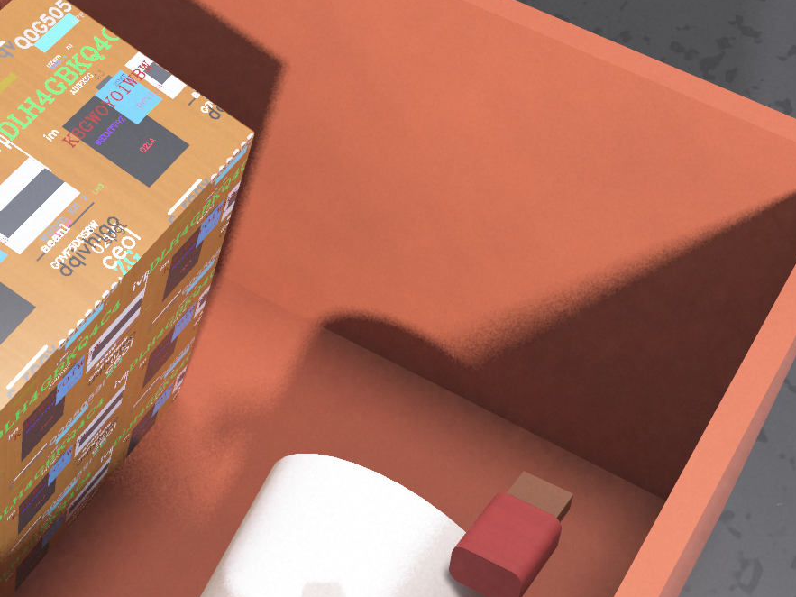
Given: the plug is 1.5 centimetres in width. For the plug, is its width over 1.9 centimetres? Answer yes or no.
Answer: no
